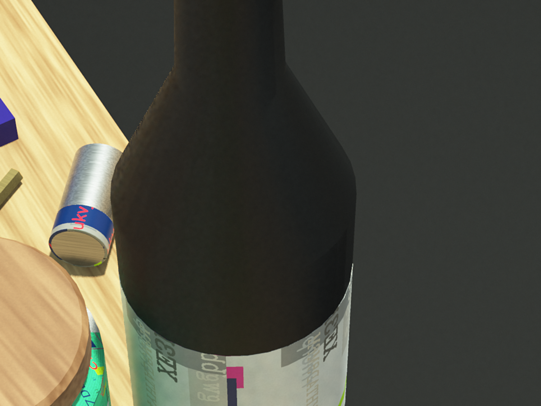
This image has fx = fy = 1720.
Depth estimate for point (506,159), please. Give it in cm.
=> 159.4 centimeters.
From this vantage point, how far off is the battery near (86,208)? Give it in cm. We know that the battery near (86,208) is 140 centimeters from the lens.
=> 140 centimeters.
